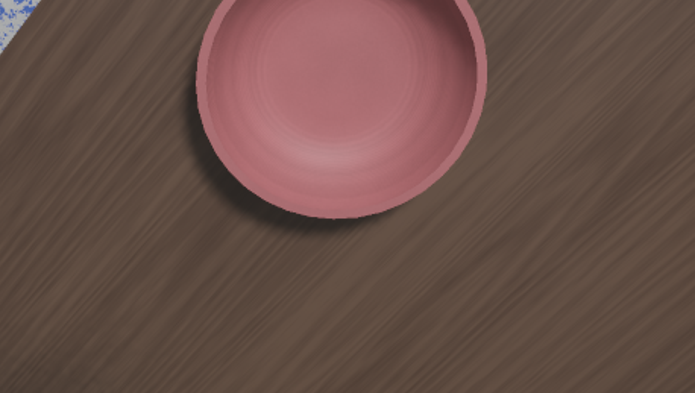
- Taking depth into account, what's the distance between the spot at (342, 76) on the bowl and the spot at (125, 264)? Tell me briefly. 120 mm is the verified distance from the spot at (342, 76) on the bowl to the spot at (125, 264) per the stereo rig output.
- 120 mm, as you mentioned.
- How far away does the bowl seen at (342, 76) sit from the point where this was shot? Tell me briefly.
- That's 362 mm.
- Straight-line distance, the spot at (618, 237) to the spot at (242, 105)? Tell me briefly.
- 168 mm
